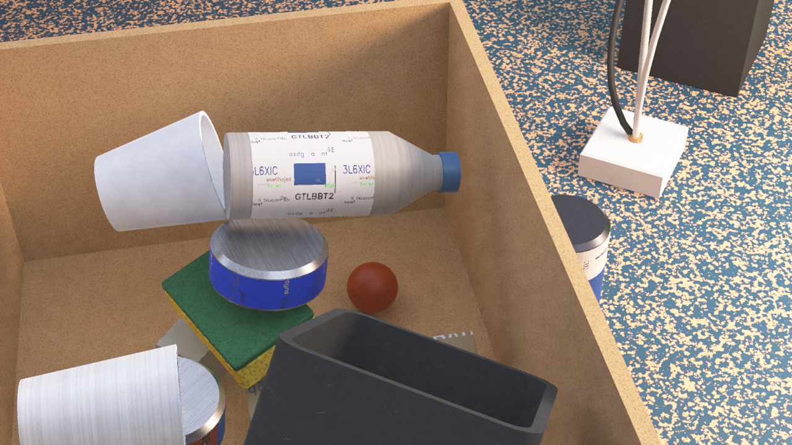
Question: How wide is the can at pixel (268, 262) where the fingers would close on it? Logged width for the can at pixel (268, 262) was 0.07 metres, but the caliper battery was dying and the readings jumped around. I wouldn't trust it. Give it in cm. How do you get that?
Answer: Distance ~ 83.7 cm
Opposite edges: (209, 264), (327, 264)
Apparent size = 327 - 209 = 118 px
Focal length ~ 1180 px
Real size = distance * apparent size / focal length = 83.7 * 118 / 1180 = 8.4 cm
